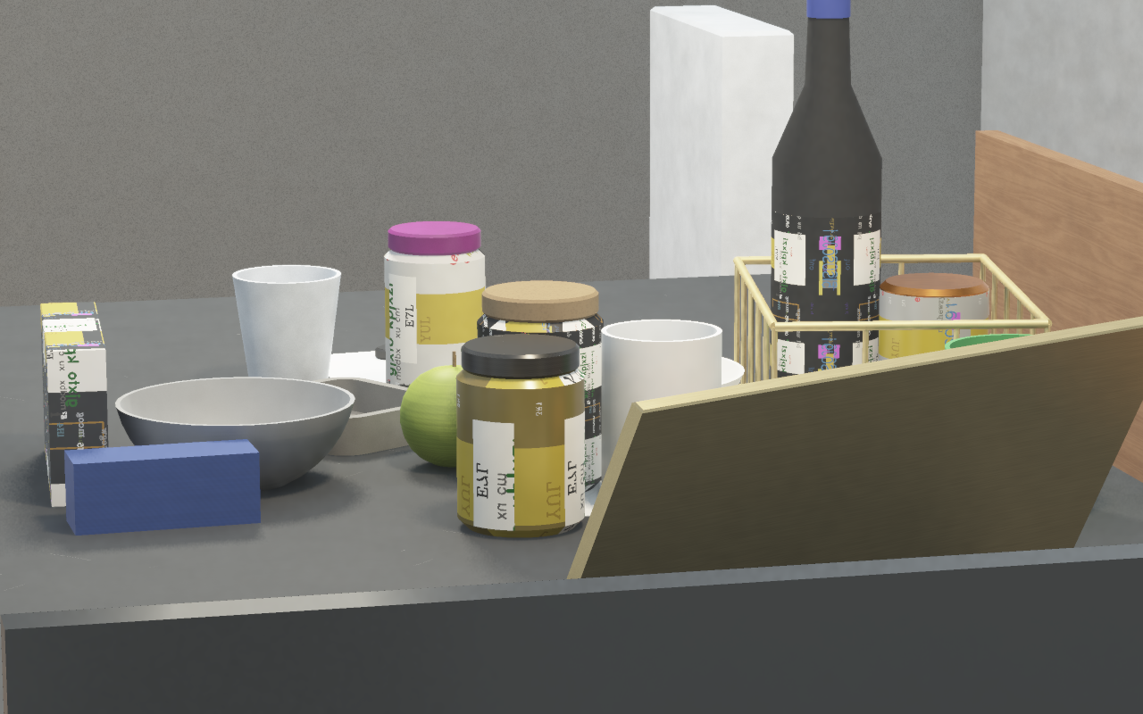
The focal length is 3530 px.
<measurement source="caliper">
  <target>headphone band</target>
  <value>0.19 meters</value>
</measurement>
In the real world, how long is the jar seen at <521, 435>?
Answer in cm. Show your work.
Distance from the camera ≈ 215.4 cm
Endpoints: (520, 334), (520, 537)
Size in the image = 537 - 334 = 203 px
True size = distance from the camera * size in the image / focal length = 215.4 * 203 / 3530 = 12.4 cm
